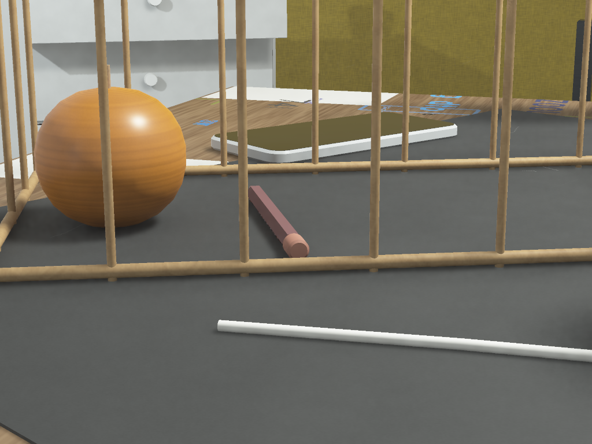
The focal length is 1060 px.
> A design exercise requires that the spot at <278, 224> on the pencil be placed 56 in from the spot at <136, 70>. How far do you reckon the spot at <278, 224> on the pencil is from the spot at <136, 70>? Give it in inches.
70.2 in
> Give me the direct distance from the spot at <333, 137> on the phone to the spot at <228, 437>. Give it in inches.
15.5 in
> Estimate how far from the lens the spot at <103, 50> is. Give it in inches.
15 in
